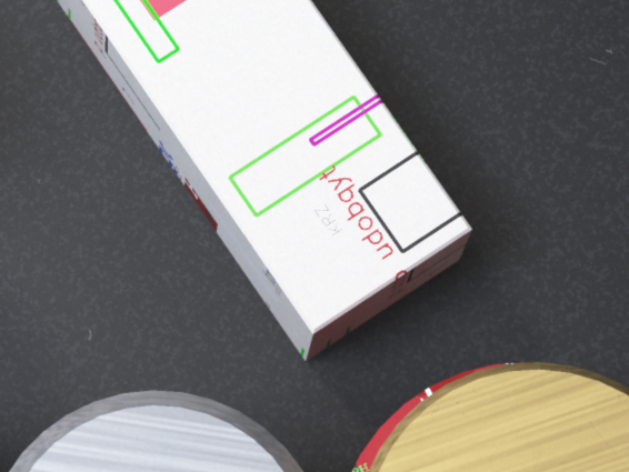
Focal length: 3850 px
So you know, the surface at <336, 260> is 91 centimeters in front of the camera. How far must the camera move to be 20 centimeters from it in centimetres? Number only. 71
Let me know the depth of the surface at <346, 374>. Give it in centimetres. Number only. 94
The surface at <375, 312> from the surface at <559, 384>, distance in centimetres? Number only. 11.4
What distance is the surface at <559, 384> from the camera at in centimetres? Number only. 83.2
